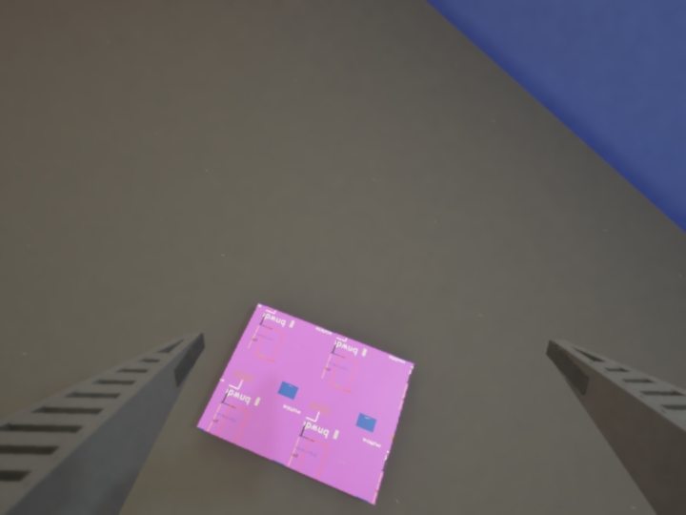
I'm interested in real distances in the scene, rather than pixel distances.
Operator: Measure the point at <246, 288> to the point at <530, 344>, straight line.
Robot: 29.8 cm.
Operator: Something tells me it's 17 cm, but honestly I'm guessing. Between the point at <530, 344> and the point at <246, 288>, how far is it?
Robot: 29.8 cm.
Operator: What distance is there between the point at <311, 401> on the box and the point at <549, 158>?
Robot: 42.5 cm.
